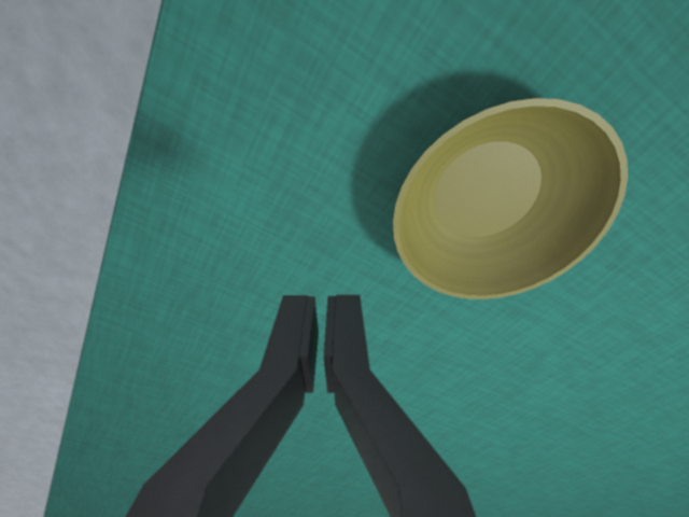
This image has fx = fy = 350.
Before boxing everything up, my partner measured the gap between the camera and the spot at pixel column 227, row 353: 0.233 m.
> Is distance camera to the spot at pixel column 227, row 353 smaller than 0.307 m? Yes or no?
Yes
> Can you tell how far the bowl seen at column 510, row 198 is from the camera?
Roughly 0.16 m
